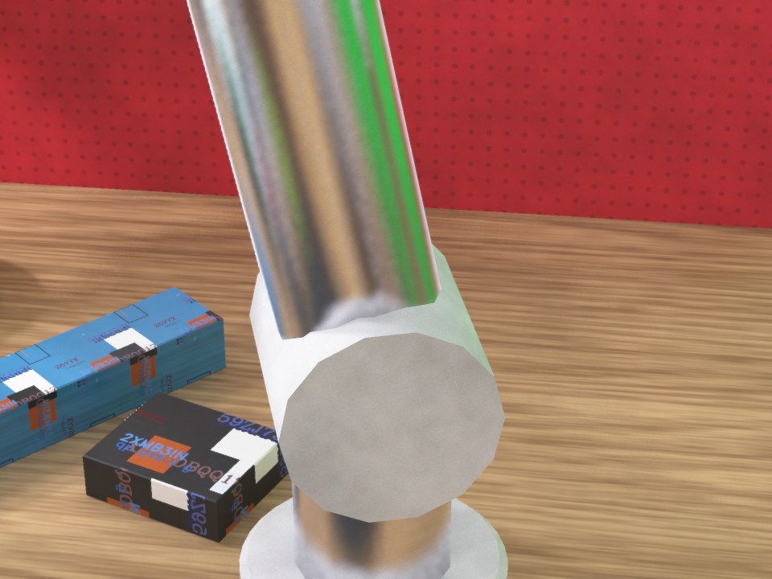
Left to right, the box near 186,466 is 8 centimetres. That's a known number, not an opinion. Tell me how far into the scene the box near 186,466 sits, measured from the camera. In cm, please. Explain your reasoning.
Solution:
Actual size = 8.0 cm, as given
Opposite edges: (107, 436), (267, 493)
Size in the image = √((267 - 107)² + (493 - 436)²) = 170 px
Focal length ≈ 1960 px
Depth = focal length · actual size / size in the image = 1960 · 8.0 / 170 = 92.2 cm
